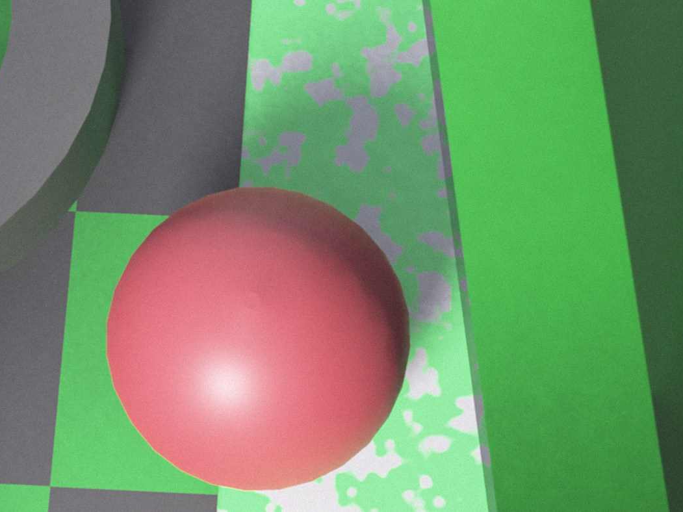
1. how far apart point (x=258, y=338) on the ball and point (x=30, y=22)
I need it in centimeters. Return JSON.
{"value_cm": 9}
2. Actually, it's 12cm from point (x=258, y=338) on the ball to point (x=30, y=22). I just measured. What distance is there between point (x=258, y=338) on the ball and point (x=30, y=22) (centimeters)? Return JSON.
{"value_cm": 12}
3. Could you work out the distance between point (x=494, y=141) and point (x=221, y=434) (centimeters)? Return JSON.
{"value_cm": 112}
